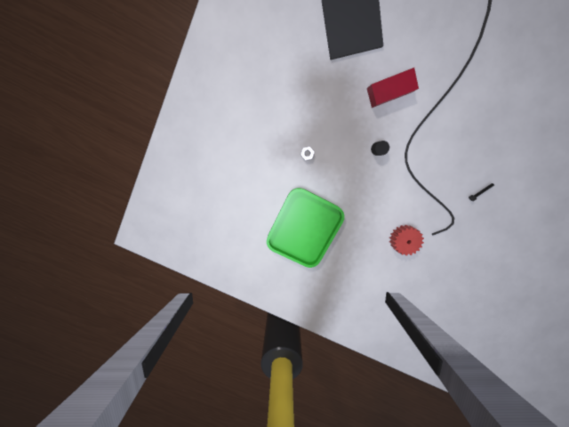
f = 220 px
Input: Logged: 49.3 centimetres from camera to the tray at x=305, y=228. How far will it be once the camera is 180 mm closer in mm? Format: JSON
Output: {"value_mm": 313}
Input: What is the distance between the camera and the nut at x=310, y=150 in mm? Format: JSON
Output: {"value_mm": 447}
